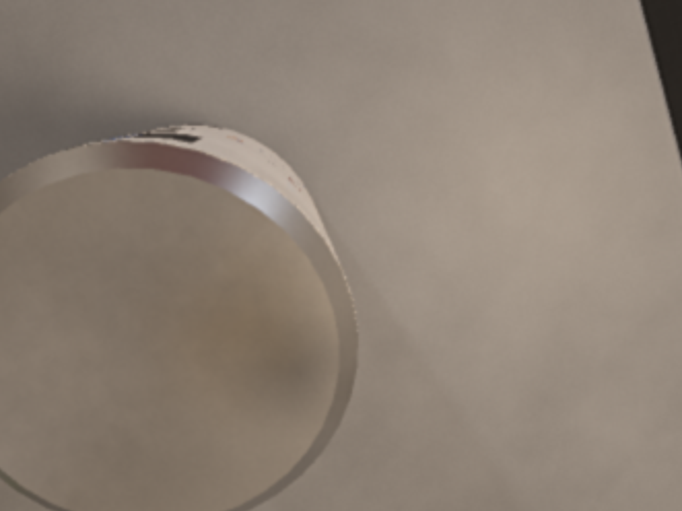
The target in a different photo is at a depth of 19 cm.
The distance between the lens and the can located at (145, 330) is 12 cm.
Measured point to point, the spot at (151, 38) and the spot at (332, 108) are 6 cm apart.
